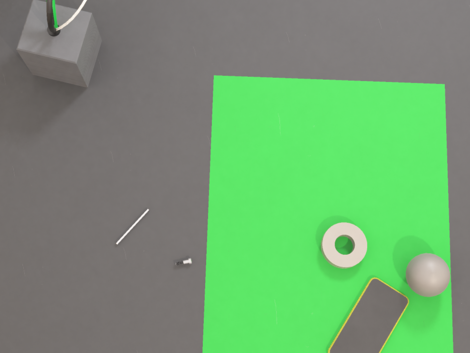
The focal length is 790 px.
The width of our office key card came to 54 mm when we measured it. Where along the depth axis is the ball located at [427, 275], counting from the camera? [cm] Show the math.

True size ≈ 6.4 cm
Endpoints: (405, 275), (449, 275)
Size in the image = 449 − 405 = 44 px
Depth = focal length × true size ÷ size in the image = 790 × 6.4 ÷ 44 = 114.9 cm
